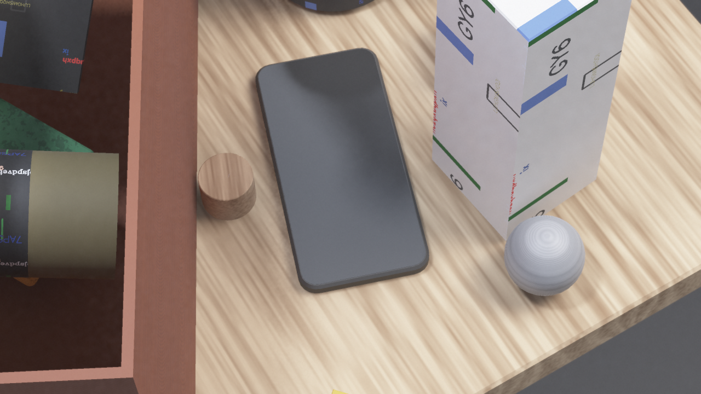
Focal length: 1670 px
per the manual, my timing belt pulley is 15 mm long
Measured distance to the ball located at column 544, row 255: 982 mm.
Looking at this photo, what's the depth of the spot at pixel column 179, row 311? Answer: 927 mm
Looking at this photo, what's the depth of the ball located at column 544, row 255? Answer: 982 mm
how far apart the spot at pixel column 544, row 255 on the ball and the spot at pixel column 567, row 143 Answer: 68 mm
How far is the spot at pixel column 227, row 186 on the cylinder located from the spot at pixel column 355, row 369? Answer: 140 mm
